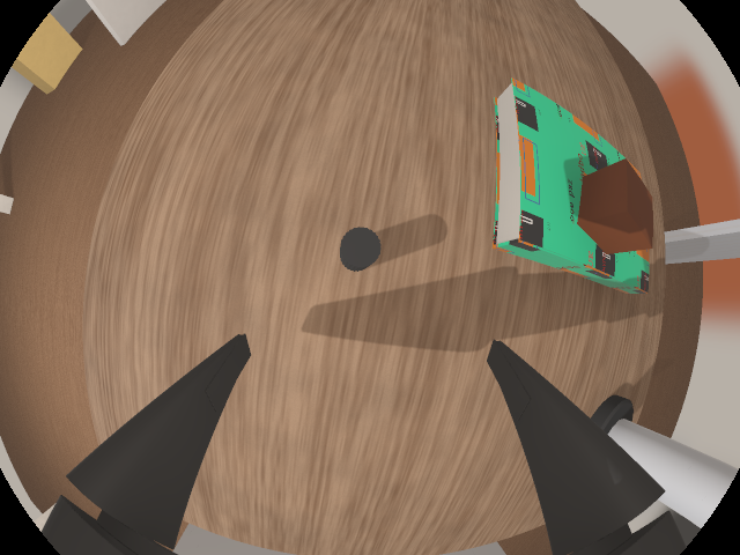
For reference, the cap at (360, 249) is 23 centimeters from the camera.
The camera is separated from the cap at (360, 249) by 23 centimeters.
